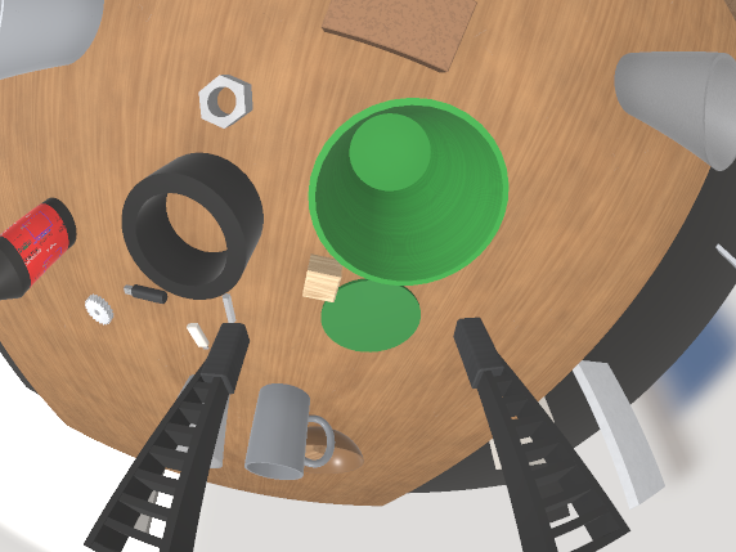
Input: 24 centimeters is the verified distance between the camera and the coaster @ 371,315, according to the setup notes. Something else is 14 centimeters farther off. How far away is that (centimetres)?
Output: It works out to 38 centimeters.
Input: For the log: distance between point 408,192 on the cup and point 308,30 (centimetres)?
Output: Straight line: 10.9 centimeters.
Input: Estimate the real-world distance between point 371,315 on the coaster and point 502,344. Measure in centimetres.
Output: Straight line: 13.8 centimeters.
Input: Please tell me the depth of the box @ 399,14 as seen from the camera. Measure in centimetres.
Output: The camera is 10.8 centimeters from the box @ 399,14.
